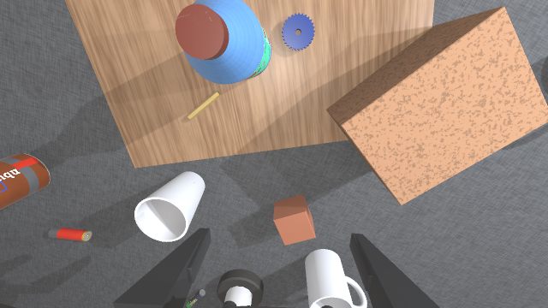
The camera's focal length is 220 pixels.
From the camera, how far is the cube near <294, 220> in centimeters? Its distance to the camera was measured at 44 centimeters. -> 44
